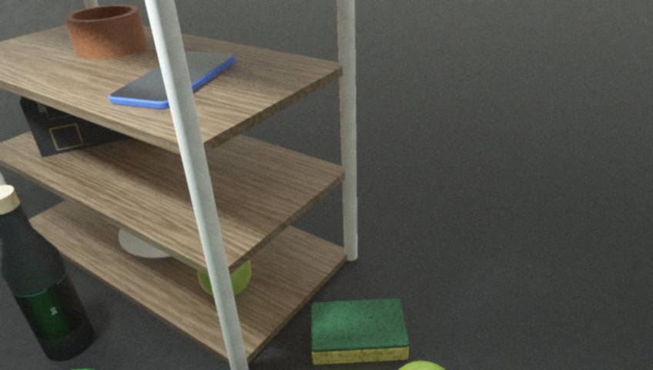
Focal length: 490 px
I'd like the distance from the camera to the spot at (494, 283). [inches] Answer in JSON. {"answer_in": 27}
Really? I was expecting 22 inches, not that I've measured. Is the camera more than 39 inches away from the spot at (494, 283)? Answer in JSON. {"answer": false}
